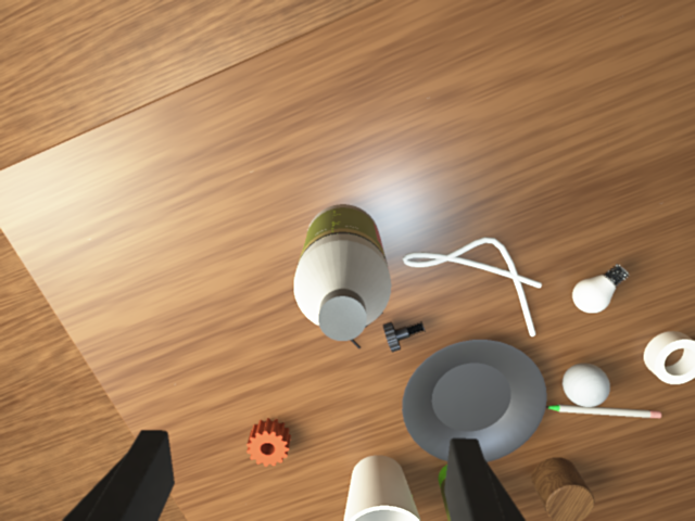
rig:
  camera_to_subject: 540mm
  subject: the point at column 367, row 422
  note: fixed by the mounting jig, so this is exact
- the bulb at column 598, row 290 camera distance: 463mm
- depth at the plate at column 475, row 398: 527mm
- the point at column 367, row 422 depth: 540mm
